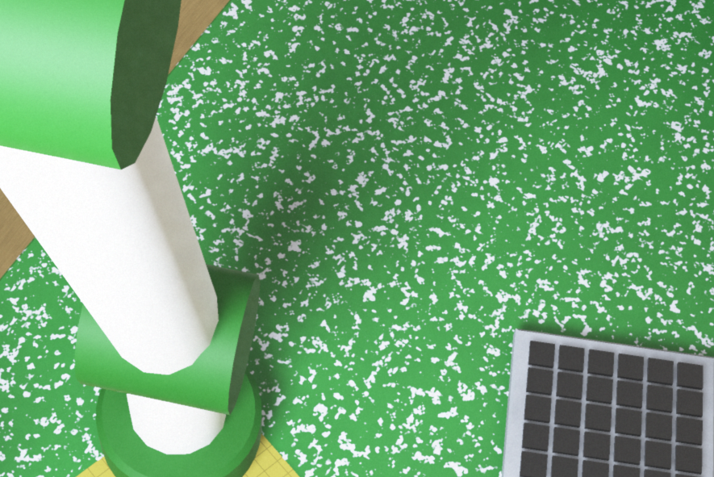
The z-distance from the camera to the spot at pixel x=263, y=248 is 1004 millimeters.
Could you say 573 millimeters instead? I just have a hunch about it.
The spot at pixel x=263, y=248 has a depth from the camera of 1004 millimeters.
